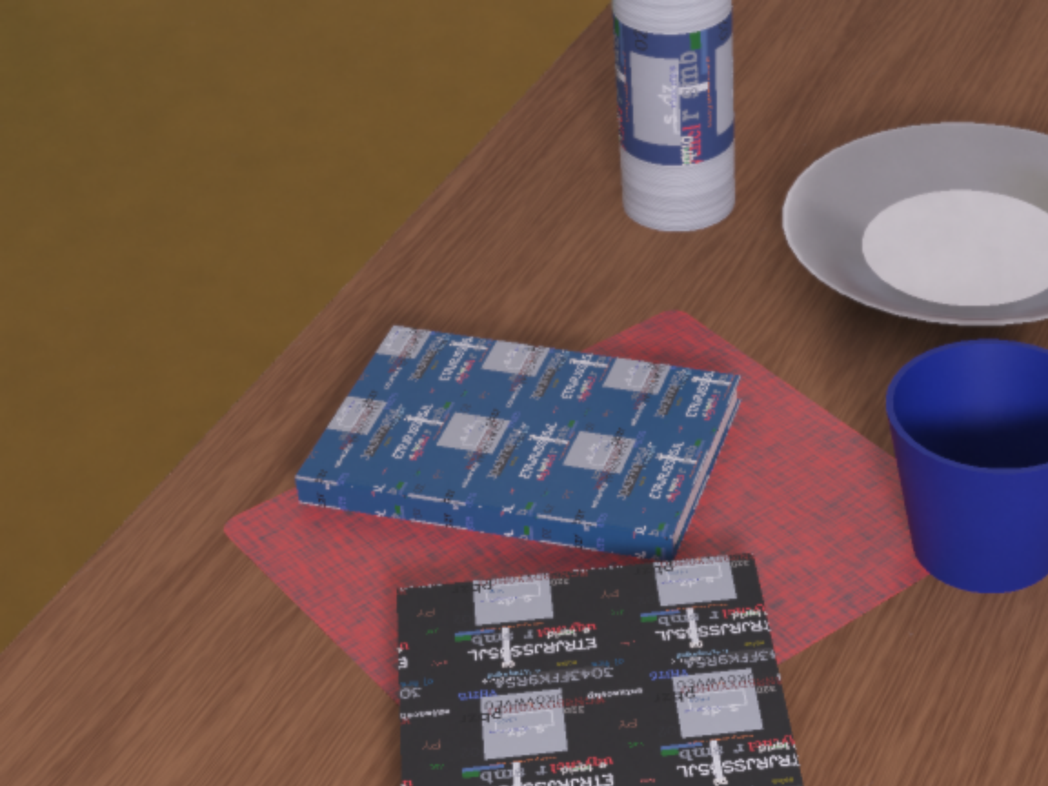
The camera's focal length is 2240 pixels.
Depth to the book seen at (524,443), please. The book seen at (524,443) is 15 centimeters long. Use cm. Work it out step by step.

True size = 15.0 cm (your figure)
Edges: (339, 411), (709, 469)
Size in the image = √((709 - 339)² + (469 - 411)²) = 375 px
Distance = focal length · true size / size in the image = 2240 · 15.0 / 375 = 89.6 cm
